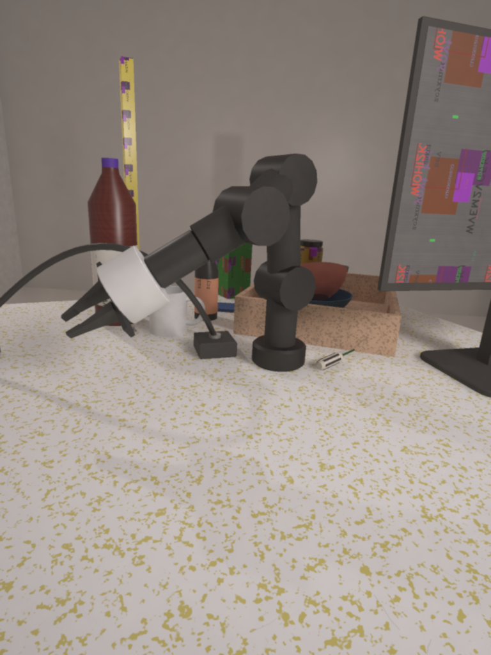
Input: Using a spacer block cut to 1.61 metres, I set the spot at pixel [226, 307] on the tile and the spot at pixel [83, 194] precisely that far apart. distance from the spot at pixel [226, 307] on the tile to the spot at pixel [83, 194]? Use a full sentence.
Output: Going straight from the spot at pixel [226, 307] on the tile to the spot at pixel [83, 194] covers 1.61 metres.
